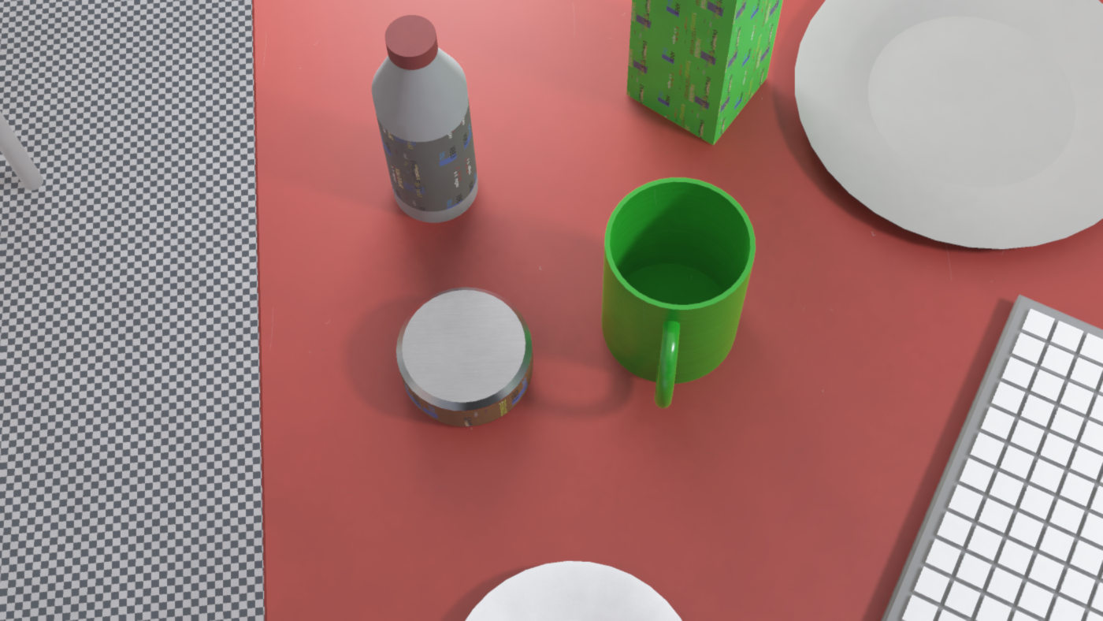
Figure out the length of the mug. It's about 134 millimetres long.
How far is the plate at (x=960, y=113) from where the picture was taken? Somewhere near 996 millimetres.
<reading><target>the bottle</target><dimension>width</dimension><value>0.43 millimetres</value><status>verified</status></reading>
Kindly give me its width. 0.43 millimetres can't be right. It looks like about 56 millimetres.
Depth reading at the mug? I'd estimate 947 millimetres.
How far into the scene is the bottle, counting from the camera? Roughly 862 millimetres.
